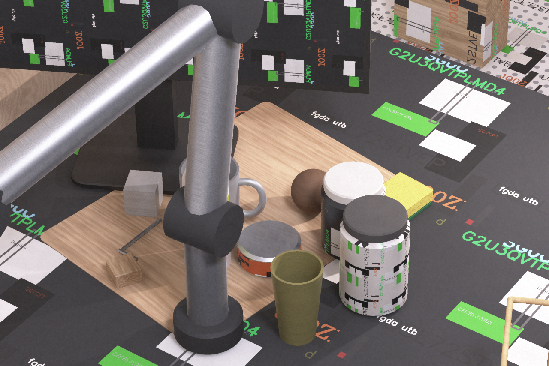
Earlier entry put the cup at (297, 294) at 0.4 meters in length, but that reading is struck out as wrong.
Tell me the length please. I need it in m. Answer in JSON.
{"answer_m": 0.12}
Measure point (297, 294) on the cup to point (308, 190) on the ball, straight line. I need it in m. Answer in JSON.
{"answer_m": 0.26}
